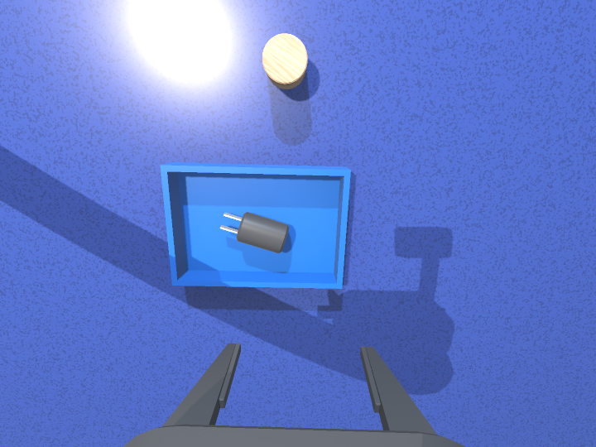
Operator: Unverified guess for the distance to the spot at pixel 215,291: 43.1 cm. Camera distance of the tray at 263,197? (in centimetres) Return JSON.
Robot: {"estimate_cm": 28.7}
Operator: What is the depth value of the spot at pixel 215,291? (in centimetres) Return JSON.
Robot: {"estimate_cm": 31.8}
